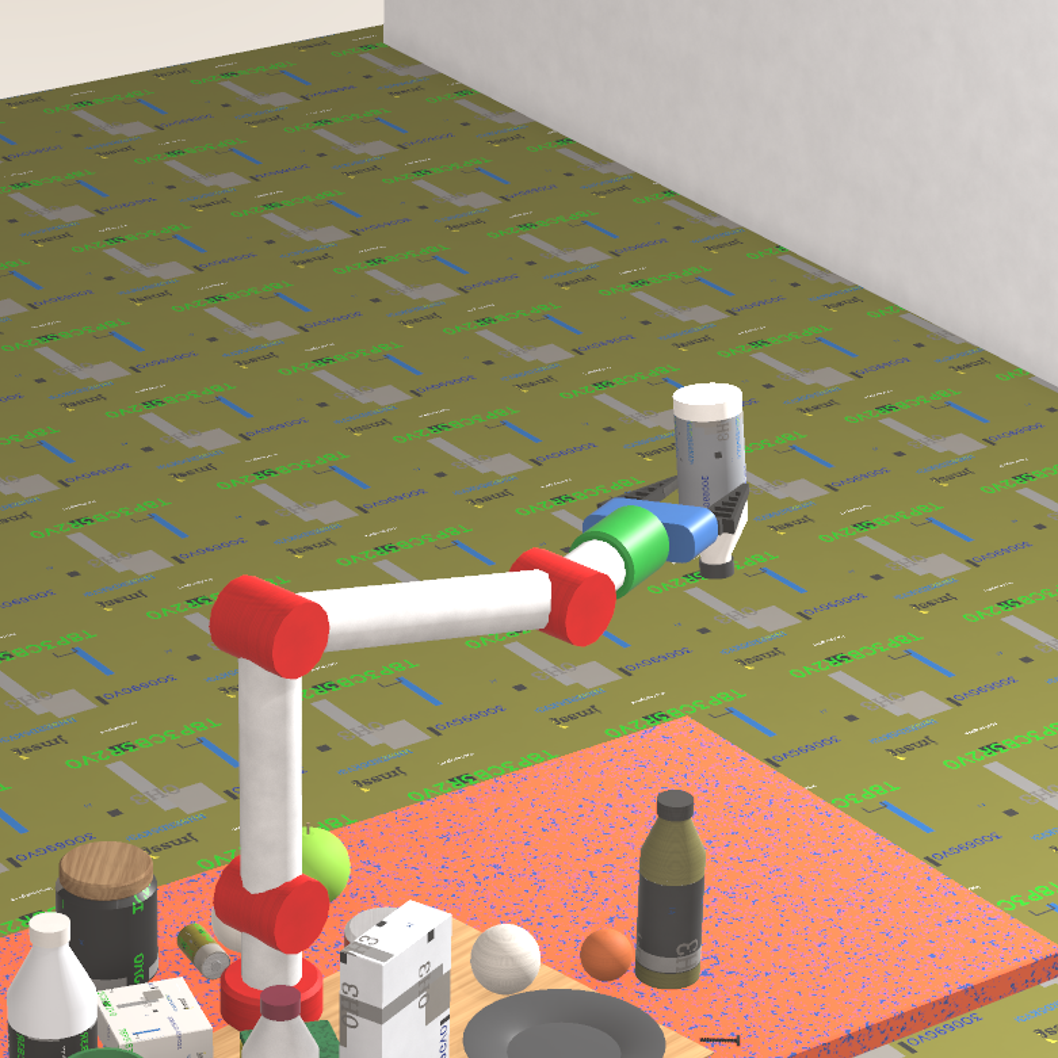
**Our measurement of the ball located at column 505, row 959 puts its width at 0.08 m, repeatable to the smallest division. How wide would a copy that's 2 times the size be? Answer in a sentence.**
It works out to 0.16 m.

